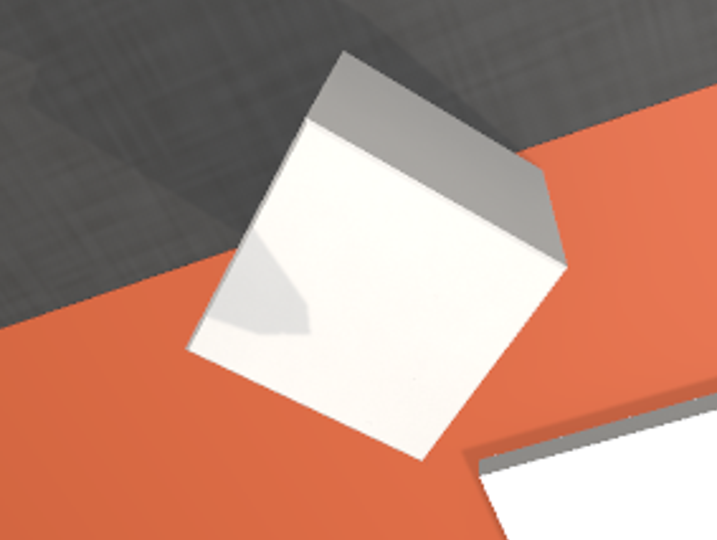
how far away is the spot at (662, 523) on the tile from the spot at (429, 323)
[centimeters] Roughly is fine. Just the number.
13
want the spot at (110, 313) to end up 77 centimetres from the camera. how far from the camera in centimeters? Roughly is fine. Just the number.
23
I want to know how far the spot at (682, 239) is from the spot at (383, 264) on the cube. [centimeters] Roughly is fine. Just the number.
9
